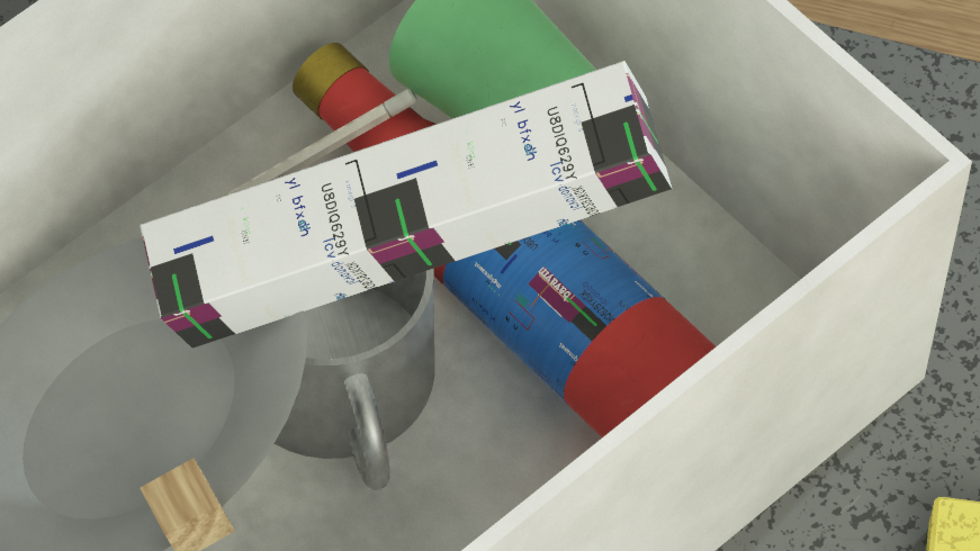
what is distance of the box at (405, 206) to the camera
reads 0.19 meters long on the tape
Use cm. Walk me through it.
Real size = 19.0 cm (as stated)
Endpoints: (154, 289), (653, 123)
Size in pixels = √((653 - 154)² + (289 - 123)²) = 526 px
Focal length ≈ 3680 px
Distance = focal length × real size / size in pixels = 3680 × 19.0 / 526 = 132.9 cm
